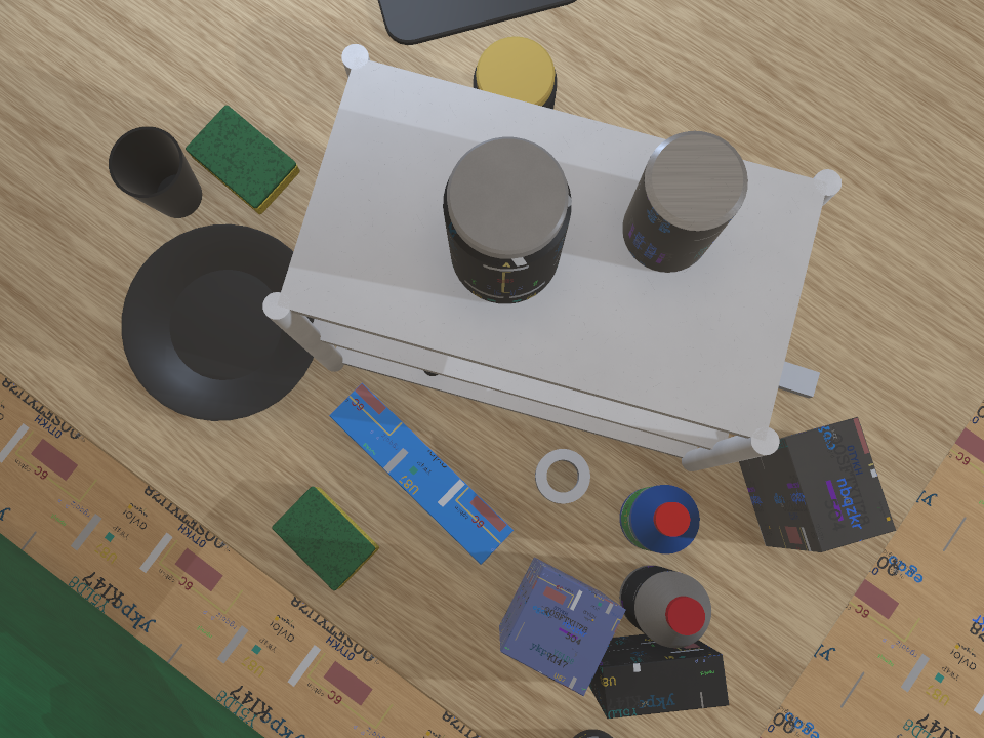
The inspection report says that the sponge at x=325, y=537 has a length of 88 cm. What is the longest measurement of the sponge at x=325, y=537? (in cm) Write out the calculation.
88 cm can't be right, so I'll go by the picture.
Depth ≈ 98.1 cm
Opposite edges: (292, 505), (358, 570)
Span in the image = √((358 - 292)² + (570 - 505)²) = 93 px
Focal length ≈ 1030 px
Real span = depth · span in the image / focal length = 98.1 · 93 / 1030 = 8.9 cm
